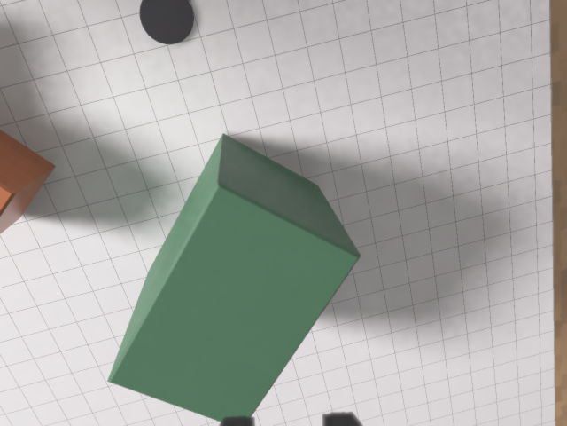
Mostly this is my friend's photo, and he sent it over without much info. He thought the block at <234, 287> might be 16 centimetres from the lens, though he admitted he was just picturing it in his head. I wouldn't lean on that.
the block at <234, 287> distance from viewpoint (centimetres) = 16.5
